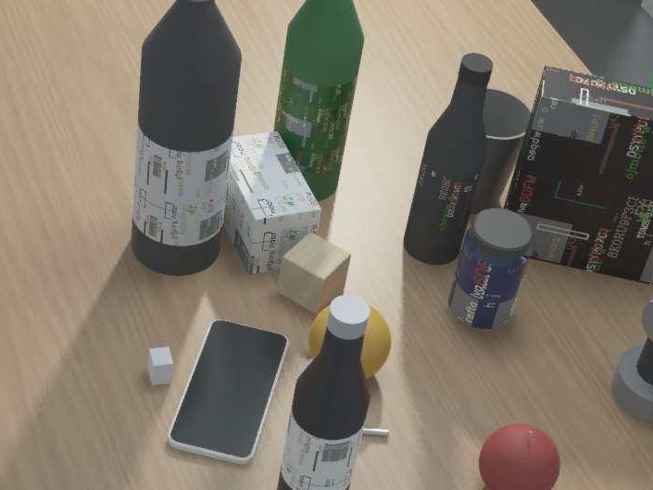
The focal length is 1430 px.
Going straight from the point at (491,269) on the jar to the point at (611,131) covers 17.8 centimeters.
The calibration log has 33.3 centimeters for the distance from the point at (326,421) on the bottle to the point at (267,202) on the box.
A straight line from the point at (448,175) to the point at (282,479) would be 36.1 centimeters long.
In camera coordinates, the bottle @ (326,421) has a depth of 110.2 centimeters.
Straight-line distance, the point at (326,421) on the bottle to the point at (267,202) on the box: 33.3 centimeters.
